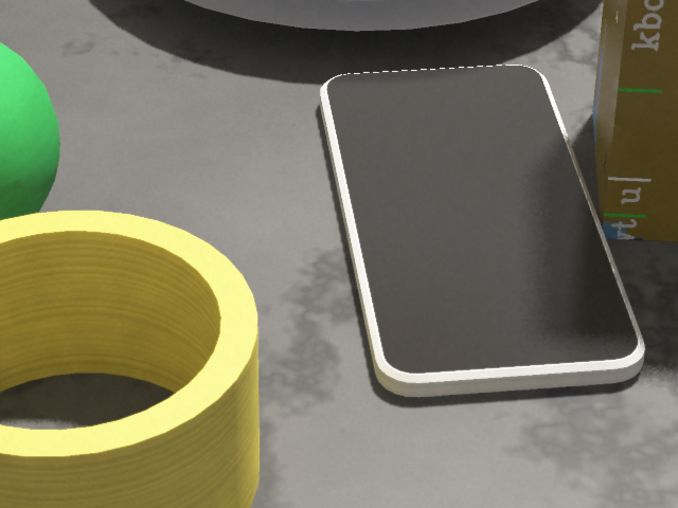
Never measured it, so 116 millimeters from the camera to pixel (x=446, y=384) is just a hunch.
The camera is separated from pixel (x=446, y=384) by 555 millimeters.
